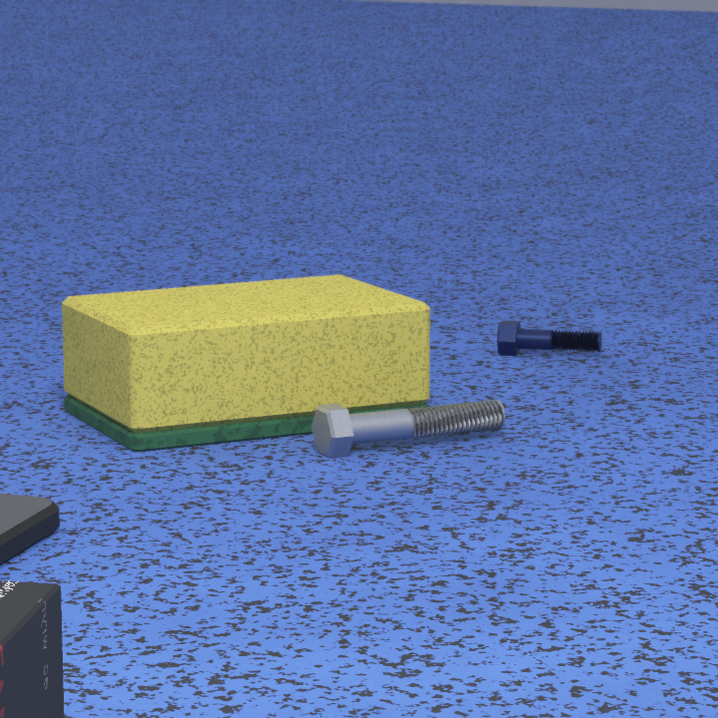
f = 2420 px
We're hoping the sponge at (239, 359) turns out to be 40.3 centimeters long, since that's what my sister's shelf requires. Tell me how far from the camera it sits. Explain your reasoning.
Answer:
Real size: about 12.5 cm
Opposite edges: (64, 377), (428, 348)
Apparent size = sqrt((428 - 64)^2 + (377 - 348)^2) = 365 px
Distance = focal length * real size / apparent size = 2420 * 12.5 / 365 = 82.9 cm
